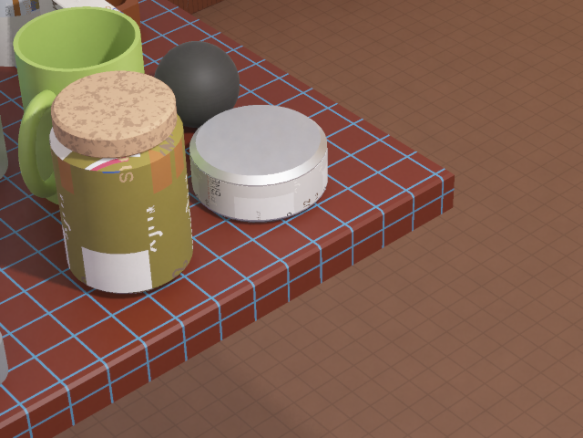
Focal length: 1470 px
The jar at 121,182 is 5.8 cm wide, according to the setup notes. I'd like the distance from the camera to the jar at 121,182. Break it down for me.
Physical span = 5.8 cm (your figure)
Endpoints: (57, 191), (185, 172)
Span in pixels = √((185 - 57)² + (191 - 172)²) = 129 px
Depth = focal length · physical span / span in pixels = 1470 · 5.8 / 129 = 66.1 cm
